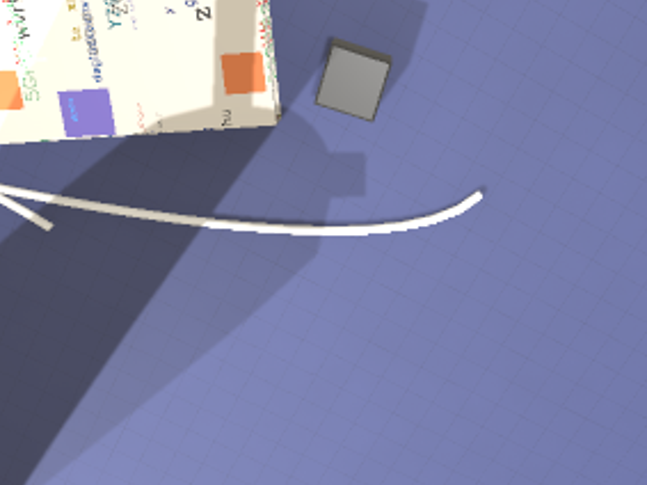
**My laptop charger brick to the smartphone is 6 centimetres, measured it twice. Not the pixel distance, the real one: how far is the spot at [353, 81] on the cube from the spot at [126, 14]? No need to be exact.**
11 centimetres.

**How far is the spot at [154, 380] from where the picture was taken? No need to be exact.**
48 centimetres.

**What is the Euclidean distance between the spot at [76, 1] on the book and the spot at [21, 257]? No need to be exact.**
14 centimetres.

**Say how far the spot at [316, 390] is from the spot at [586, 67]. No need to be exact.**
22 centimetres.

